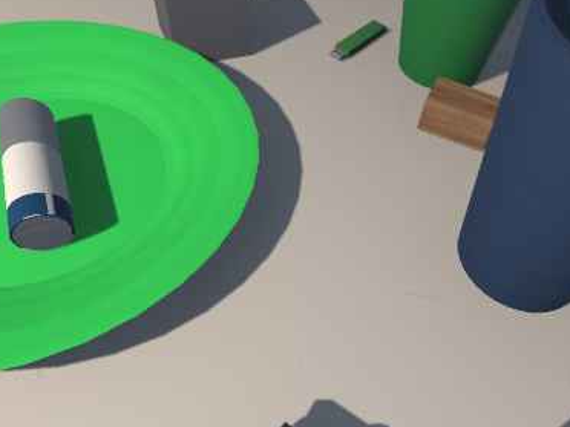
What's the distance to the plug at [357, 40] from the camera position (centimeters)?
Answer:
Roughly 30cm from the viewpoint.
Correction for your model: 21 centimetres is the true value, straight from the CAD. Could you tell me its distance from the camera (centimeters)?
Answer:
21cm, as you mentioned.
